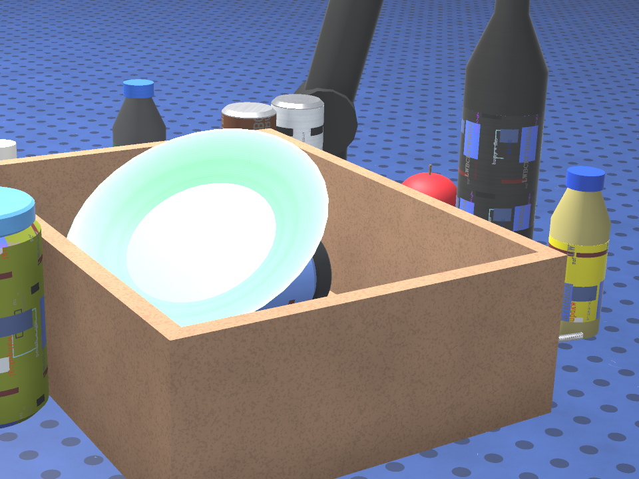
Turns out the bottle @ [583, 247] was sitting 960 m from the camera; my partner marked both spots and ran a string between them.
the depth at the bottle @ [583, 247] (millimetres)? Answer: Roughly 955 mm. The 960 m figure must have the wrong number or unit.
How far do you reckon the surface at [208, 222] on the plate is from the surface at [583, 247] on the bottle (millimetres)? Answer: It's about 301 mm.
